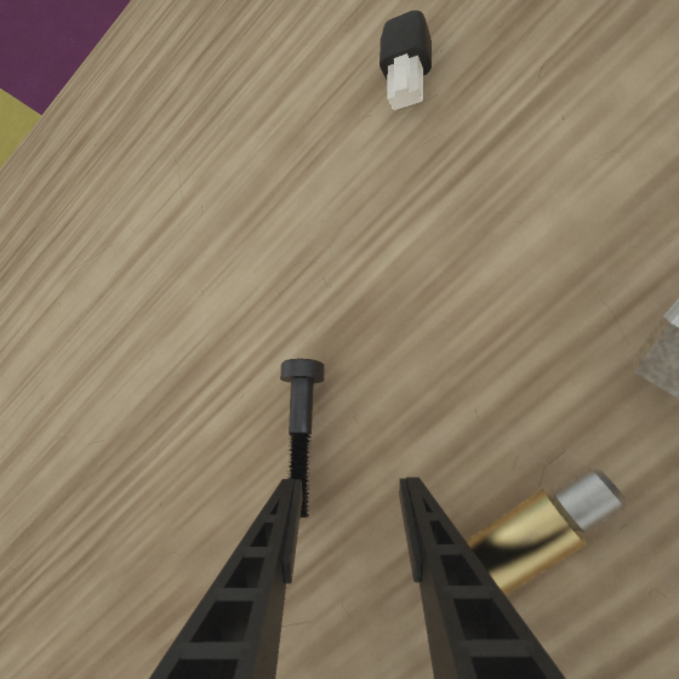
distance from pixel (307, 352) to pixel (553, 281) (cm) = 9
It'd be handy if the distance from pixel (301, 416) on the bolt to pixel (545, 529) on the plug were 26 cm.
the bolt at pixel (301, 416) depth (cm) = 15
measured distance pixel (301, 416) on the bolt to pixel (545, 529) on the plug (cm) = 8
